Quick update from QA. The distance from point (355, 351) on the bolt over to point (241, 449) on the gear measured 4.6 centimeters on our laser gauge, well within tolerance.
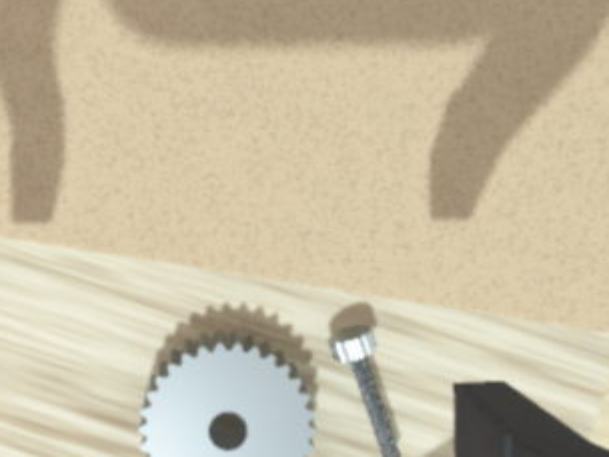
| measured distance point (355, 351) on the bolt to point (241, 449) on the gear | 4.6 centimeters |
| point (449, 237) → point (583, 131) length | 4.4 centimeters |
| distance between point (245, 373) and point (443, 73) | 10.8 centimeters |
